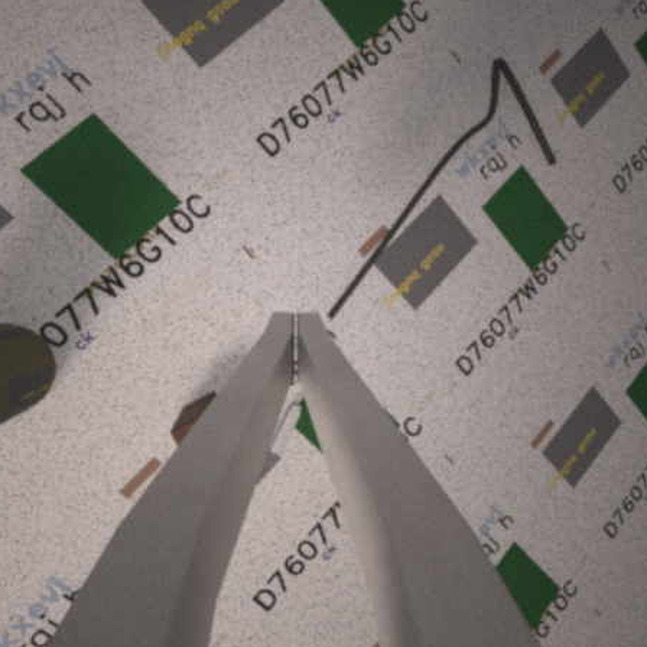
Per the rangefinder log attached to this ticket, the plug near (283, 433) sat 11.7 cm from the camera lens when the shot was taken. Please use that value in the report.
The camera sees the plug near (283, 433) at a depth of 11.7 cm.
